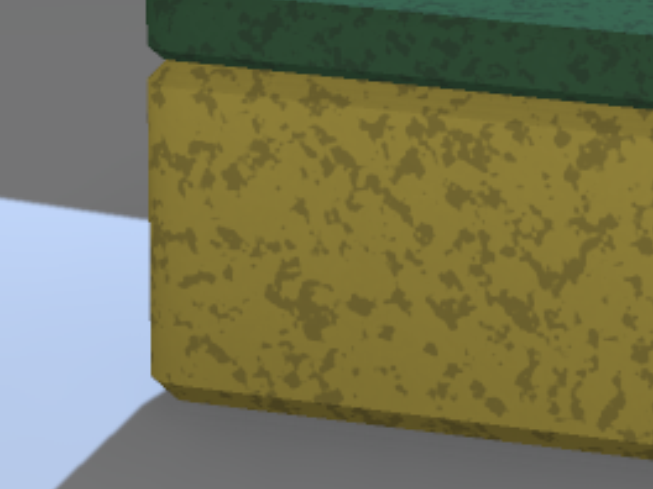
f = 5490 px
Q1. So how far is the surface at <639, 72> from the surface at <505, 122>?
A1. approximately 1.2 centimeters

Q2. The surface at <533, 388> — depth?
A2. approximately 43.7 centimeters

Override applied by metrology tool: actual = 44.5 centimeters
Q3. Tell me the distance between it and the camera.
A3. 44.5 centimeters

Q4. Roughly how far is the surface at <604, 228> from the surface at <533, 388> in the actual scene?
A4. approximately 1.5 centimeters

